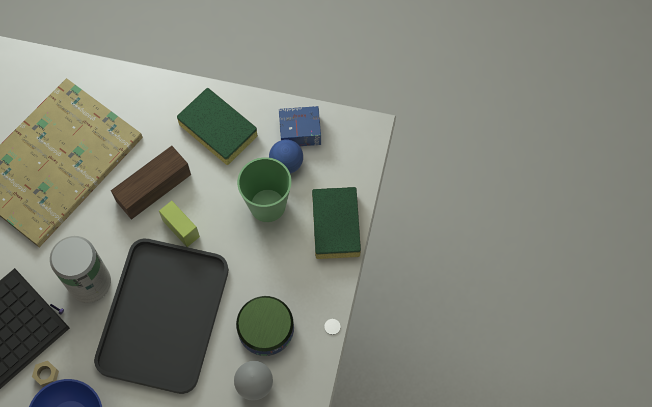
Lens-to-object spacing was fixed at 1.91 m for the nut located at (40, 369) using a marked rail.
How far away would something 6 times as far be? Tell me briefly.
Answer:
That comes to 11.46 m.
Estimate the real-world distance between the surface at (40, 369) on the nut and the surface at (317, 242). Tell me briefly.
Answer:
I get 0.56 m.
